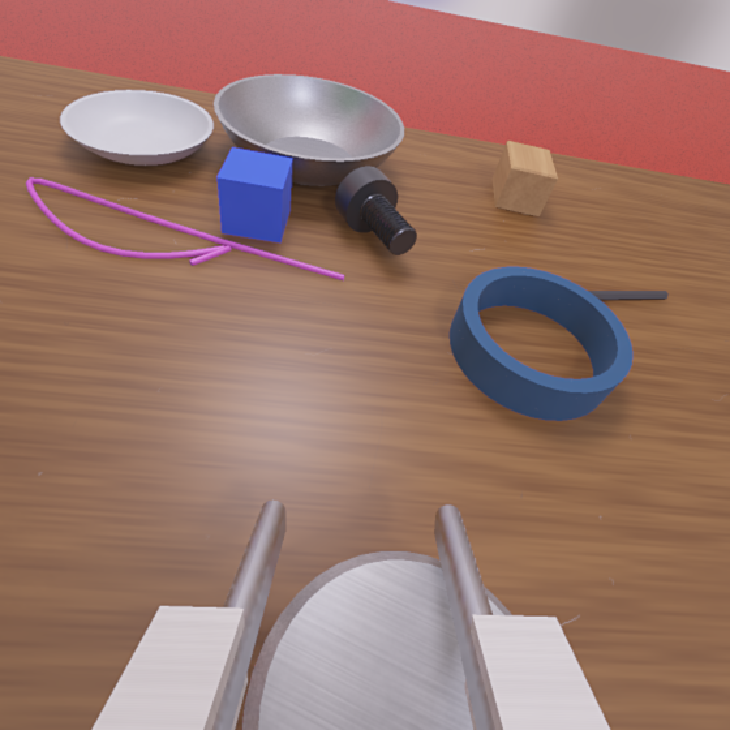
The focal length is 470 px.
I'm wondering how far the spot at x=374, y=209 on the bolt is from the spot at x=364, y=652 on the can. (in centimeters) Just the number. 23.7
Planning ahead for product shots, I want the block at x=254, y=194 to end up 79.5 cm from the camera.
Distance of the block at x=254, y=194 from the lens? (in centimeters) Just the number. 26.8
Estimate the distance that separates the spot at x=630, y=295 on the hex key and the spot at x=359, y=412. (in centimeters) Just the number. 21.1
